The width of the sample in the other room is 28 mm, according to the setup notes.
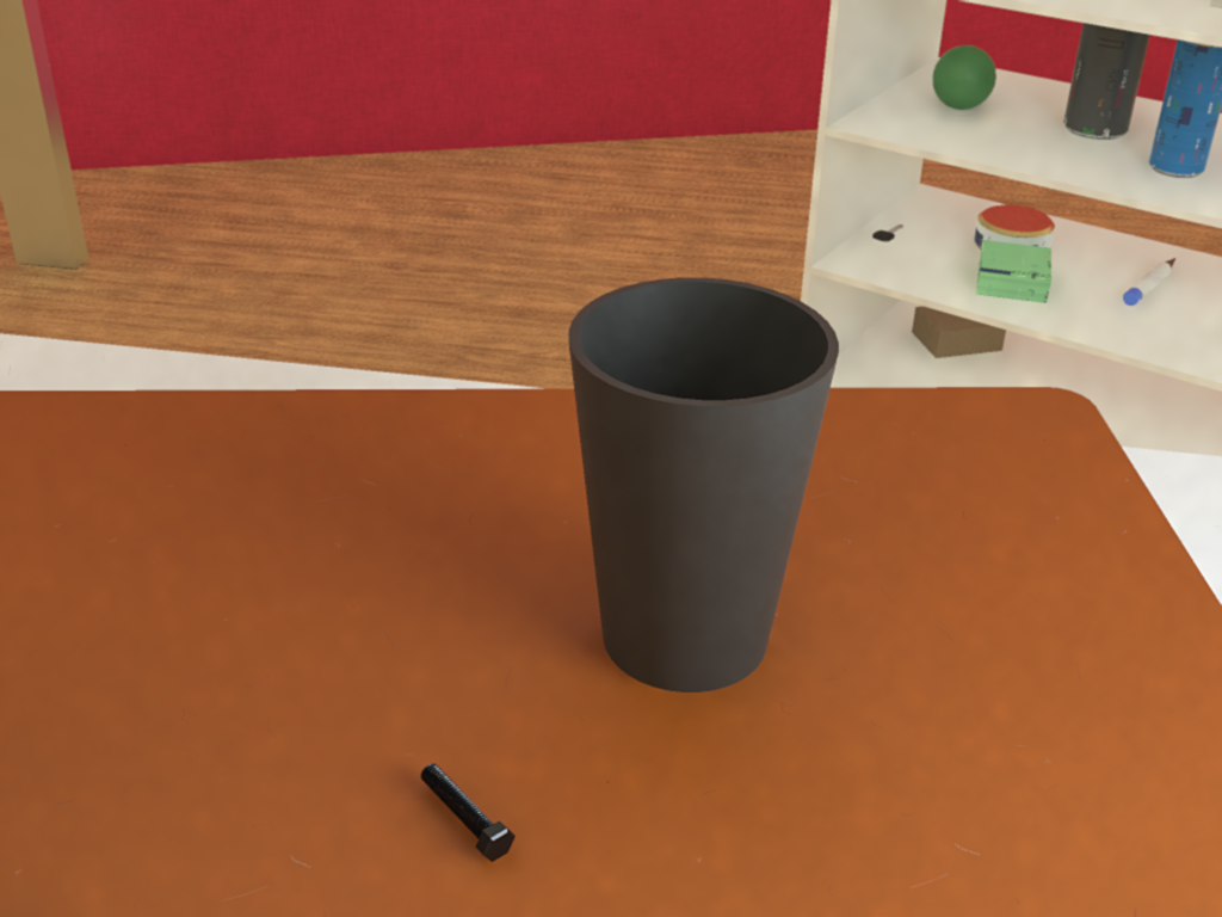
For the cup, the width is 65 mm.
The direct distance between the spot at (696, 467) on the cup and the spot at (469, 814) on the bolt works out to 114 mm.
